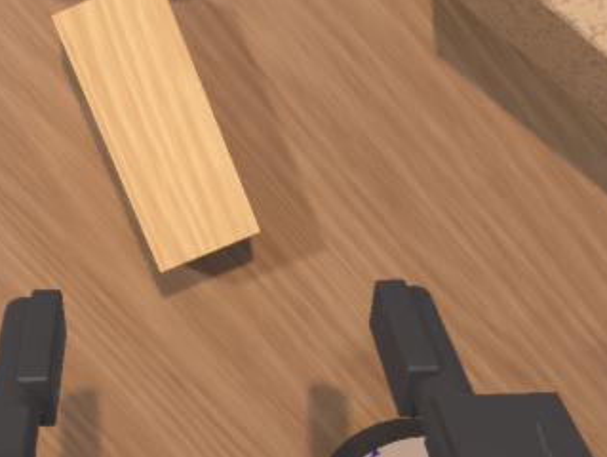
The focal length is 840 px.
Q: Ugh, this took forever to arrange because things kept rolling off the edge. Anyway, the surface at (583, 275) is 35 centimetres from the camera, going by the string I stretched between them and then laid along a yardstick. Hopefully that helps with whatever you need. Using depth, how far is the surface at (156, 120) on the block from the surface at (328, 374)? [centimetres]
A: 12.5 cm.
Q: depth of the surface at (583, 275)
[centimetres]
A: 35 cm.
